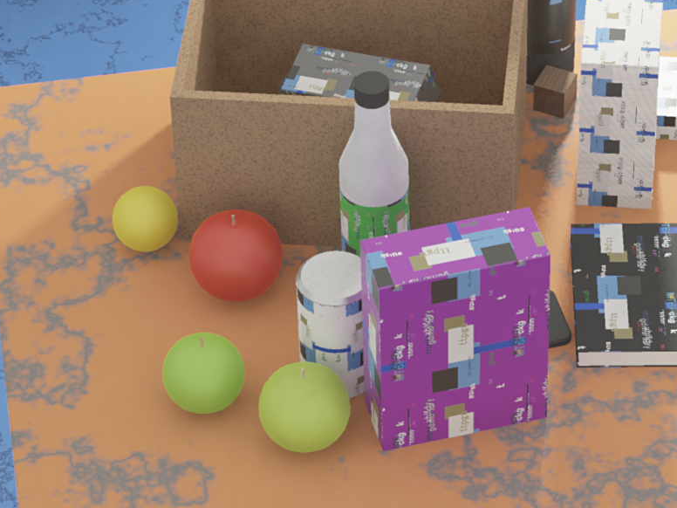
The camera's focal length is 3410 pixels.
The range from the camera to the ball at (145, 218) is 304 centimeters.
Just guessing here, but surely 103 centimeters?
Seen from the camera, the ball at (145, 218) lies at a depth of 304 centimeters.
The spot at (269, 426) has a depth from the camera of 286 centimeters.
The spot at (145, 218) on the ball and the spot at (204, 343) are 18 centimeters apart.
